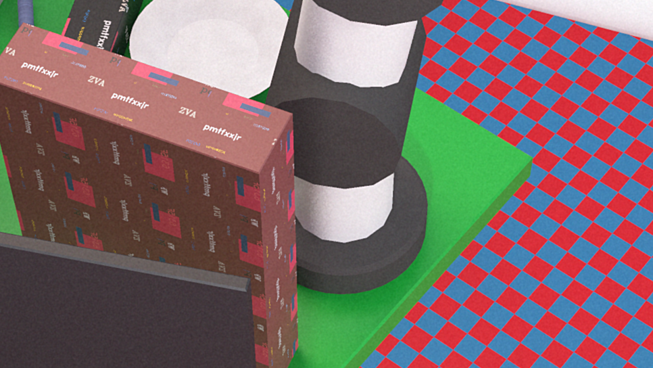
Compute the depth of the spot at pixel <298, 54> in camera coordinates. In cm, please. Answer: 128 cm
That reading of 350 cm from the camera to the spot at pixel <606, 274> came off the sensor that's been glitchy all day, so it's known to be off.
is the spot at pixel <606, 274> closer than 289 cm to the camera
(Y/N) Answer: Y
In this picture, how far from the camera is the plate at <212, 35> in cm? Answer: 159 cm
